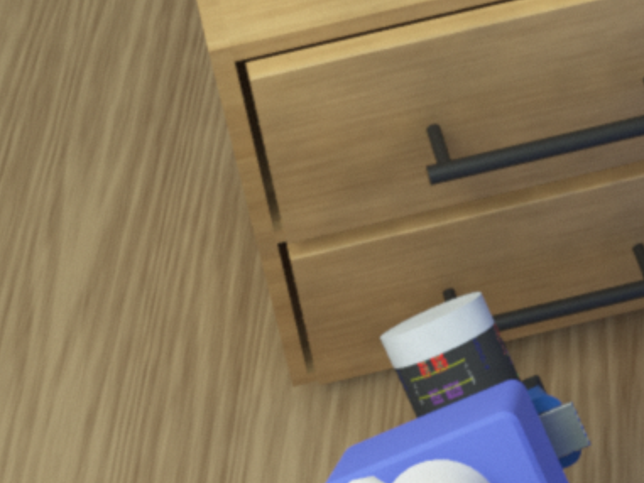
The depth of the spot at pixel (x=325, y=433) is 42.6 in.
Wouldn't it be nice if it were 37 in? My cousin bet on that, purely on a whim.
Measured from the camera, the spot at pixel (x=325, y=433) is 42.6 in away.
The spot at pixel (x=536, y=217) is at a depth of 39 in.
